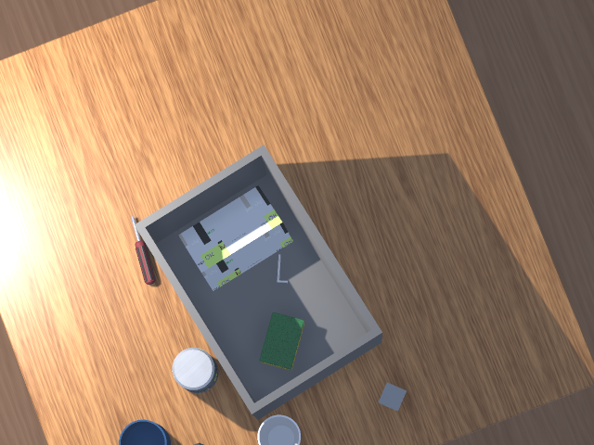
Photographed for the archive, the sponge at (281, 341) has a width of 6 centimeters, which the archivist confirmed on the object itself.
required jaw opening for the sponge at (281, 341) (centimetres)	6
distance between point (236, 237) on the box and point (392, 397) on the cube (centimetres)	39
